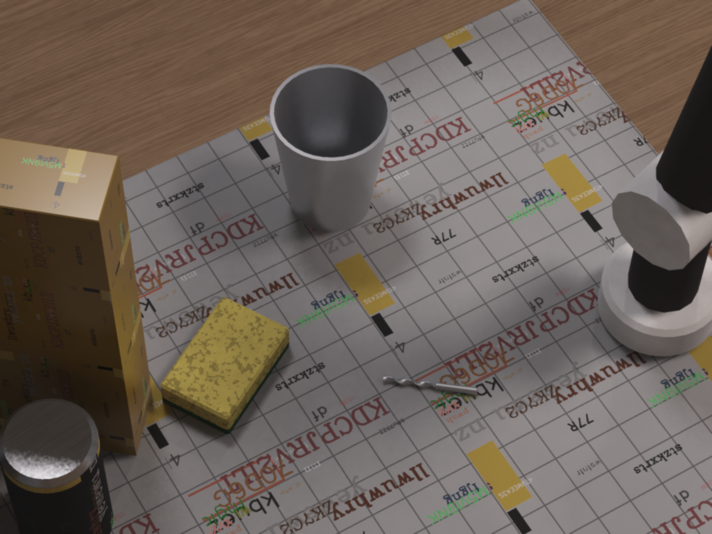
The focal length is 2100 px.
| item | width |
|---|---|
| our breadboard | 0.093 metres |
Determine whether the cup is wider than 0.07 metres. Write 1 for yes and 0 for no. 1
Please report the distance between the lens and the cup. 1.6 metres
